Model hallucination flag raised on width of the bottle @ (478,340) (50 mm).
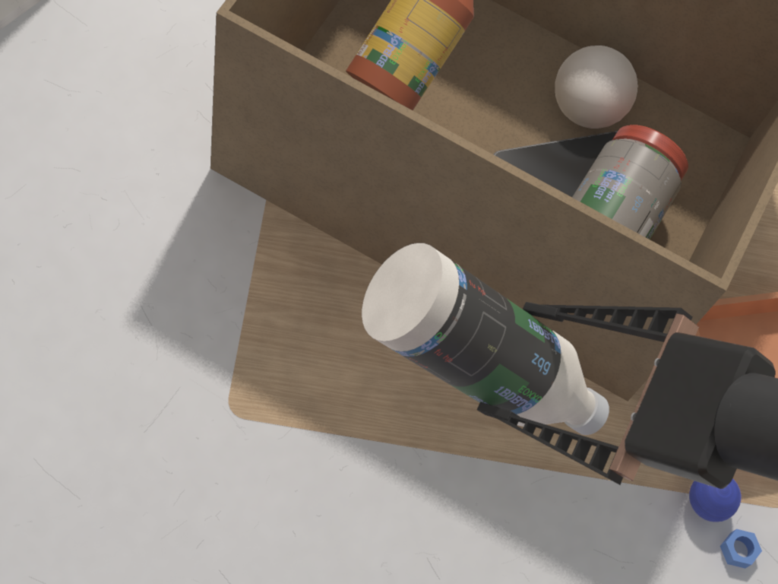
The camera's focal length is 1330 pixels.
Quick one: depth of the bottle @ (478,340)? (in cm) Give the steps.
Physical span: about 6.4 cm
Edges: (461, 391), (517, 306)
Apparent span = sqrt((517 - 461)^2 + (391 - 306)^2) = 102 px
Distance from the camera = focal length * physical span / apparent span = 1330 * 6.4 / 102 = 83.5 cm
